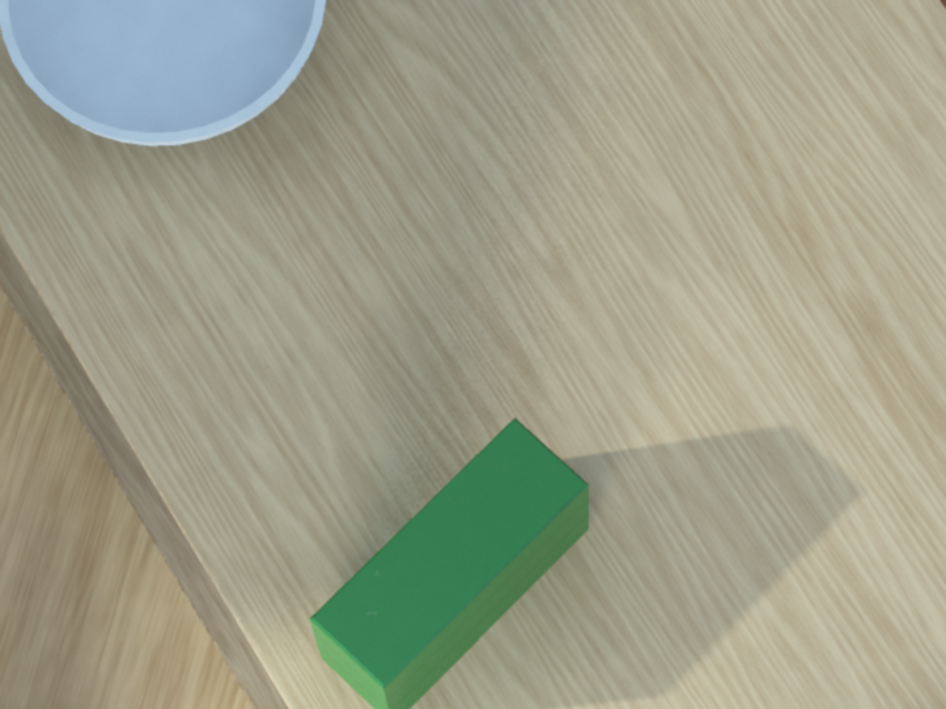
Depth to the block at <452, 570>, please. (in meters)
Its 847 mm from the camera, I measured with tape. 0.847 m
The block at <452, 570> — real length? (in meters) 0.085 m
